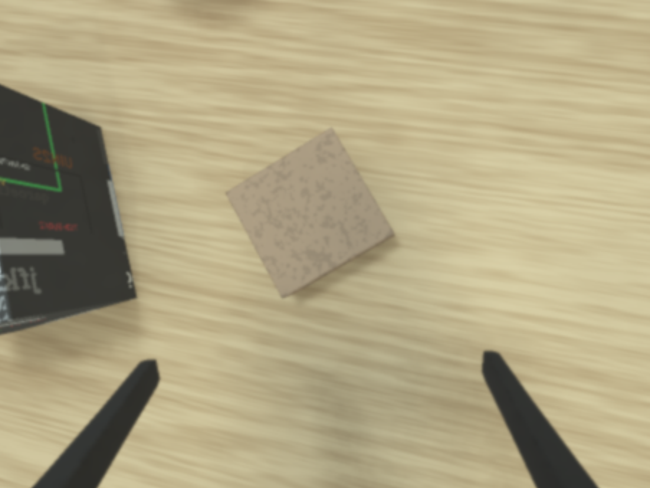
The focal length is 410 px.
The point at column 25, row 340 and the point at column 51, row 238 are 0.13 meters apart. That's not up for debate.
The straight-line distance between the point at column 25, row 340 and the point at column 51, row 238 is 0.13 meters.
